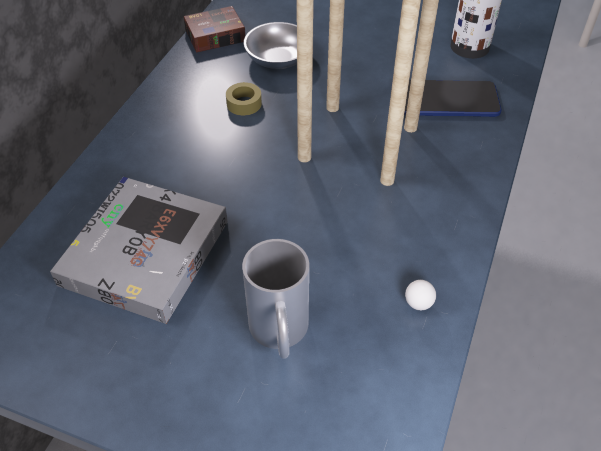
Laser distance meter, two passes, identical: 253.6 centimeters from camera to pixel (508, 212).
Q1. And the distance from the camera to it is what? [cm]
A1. 253.6 centimeters

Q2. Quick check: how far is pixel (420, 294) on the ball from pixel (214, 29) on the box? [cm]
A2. ~75.1 centimeters

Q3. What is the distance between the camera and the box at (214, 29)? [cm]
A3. ~141.9 centimeters

